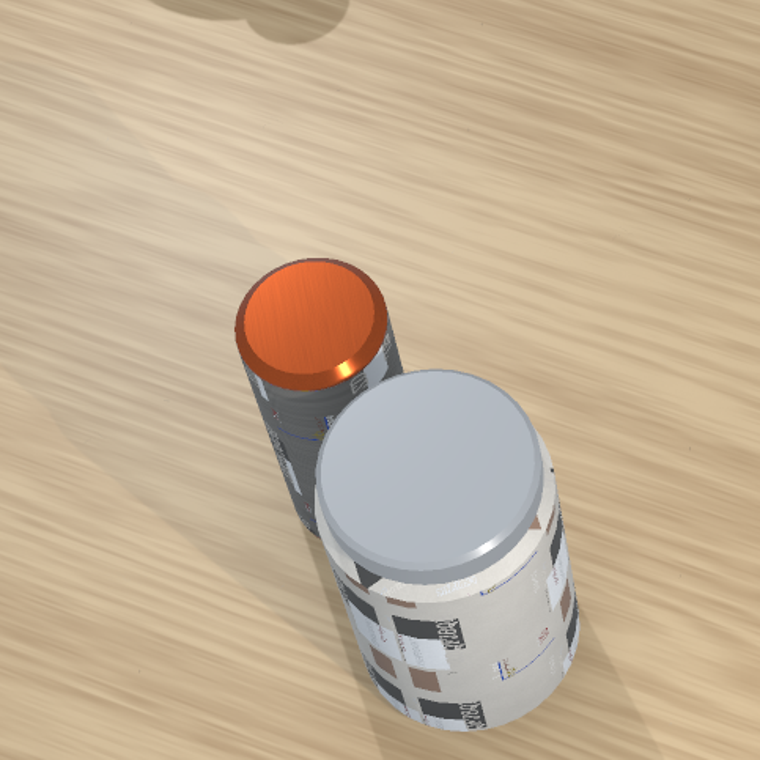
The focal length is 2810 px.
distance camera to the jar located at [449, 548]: 92 cm.
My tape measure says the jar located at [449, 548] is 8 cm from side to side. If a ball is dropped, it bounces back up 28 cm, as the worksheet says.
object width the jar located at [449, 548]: 8 cm.
